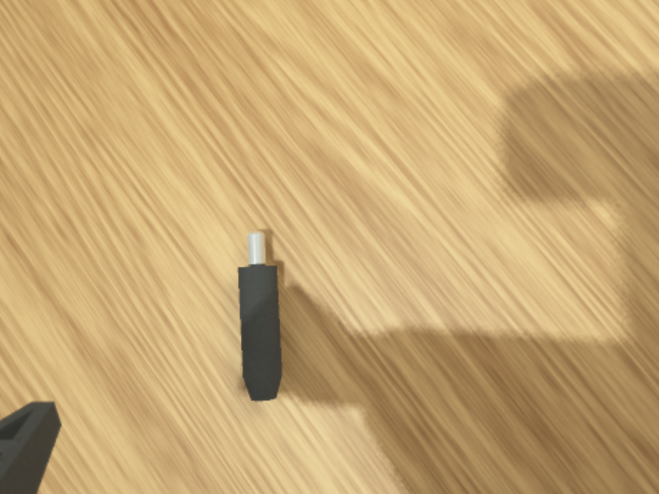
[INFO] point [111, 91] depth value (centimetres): 22
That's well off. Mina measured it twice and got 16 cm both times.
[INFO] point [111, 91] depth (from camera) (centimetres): 16
